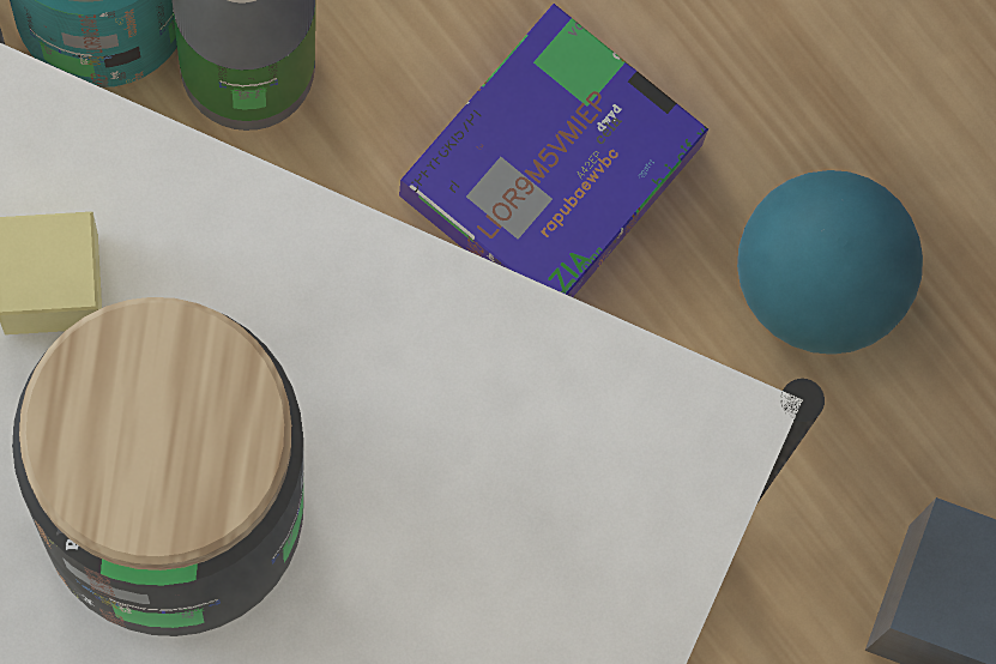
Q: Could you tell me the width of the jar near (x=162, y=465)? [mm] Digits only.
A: 82
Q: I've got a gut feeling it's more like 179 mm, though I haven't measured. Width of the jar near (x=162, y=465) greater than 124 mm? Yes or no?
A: No.
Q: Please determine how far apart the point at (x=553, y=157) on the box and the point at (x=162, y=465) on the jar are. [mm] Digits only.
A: 469
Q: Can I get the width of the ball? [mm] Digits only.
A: 70
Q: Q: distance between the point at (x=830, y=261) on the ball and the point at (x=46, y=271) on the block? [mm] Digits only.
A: 383
